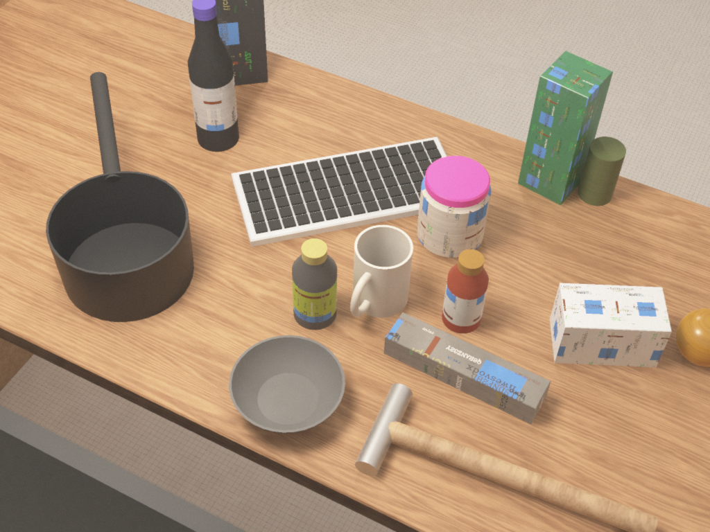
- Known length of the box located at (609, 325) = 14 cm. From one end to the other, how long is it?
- 14 cm
